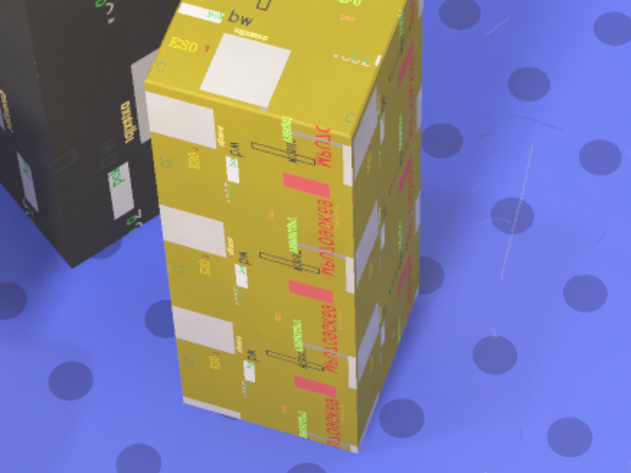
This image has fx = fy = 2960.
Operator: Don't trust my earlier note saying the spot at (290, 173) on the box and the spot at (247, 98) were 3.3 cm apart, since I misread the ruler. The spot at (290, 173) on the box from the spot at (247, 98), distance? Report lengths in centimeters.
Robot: 3.4
